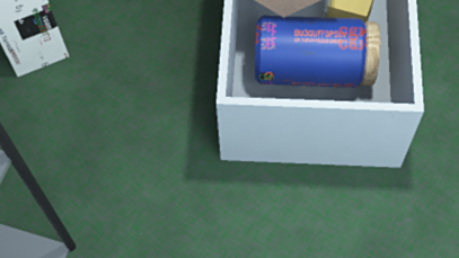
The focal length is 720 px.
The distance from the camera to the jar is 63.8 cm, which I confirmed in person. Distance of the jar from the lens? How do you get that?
Distance from the camera ≈ 63.8 cm (from the question)
Answer: 63.8 cm
